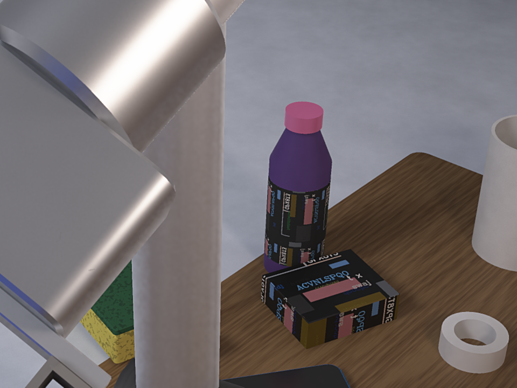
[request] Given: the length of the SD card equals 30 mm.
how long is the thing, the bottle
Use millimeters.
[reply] 138 millimetres
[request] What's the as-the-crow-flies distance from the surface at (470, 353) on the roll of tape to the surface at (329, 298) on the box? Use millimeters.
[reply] 115 millimetres
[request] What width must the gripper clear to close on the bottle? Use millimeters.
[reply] 49 millimetres
